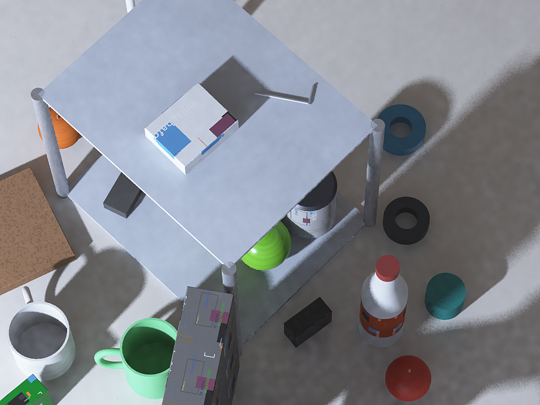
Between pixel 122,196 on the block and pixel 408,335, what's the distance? 1.4 feet.
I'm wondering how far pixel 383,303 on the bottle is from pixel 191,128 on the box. 1.1 feet.
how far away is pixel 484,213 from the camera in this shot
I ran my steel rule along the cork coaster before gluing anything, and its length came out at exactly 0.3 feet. 9.7 feet.
